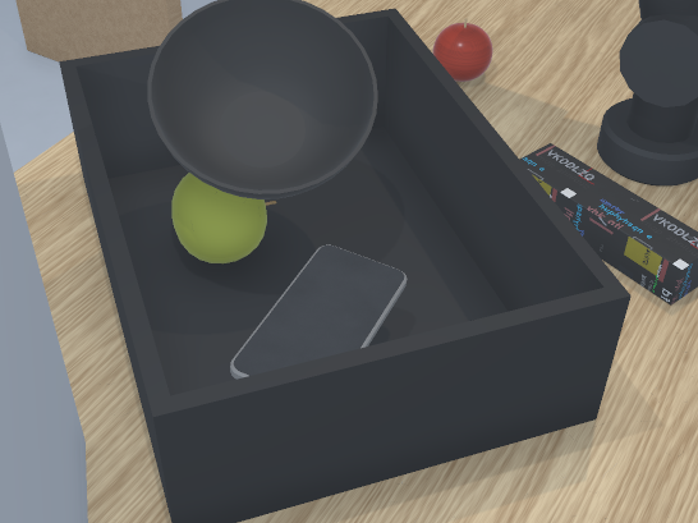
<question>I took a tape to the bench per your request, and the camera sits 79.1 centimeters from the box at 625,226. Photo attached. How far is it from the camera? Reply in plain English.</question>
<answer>79.1 centimeters, as you mentioned.</answer>
